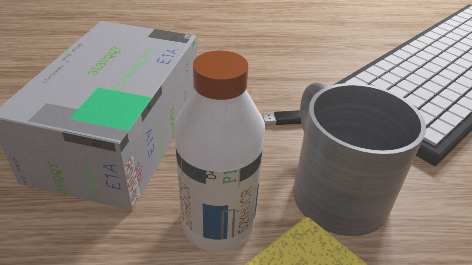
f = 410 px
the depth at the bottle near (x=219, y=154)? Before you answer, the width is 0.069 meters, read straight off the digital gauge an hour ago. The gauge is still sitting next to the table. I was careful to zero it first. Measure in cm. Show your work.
True size = 6.9 cm (given)
Opposite edges: (176, 154), (262, 148)
Size in the image = sqrt((262 - 176)^2 + (154 - 148)^2) = 86 px
Depth = focal length * true size / size in the image = 410 * 6.9 / 86 = 32.9 cm
